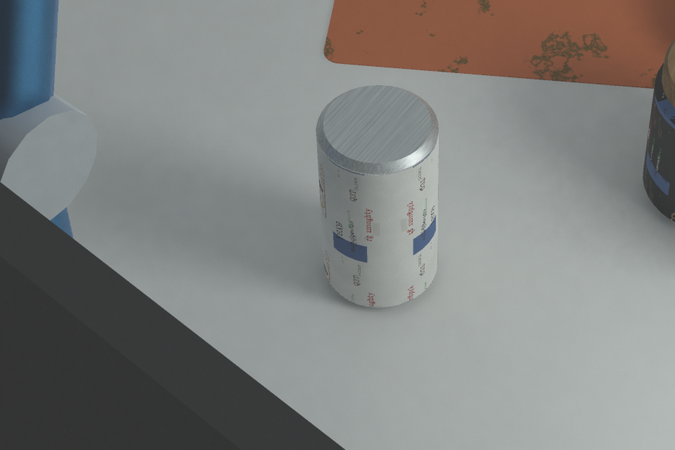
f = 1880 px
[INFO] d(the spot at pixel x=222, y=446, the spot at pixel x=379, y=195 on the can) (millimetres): 470
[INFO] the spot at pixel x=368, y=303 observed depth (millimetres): 1075
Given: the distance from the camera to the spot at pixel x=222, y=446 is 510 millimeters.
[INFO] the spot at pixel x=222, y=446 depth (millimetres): 510
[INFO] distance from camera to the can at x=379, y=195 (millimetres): 941
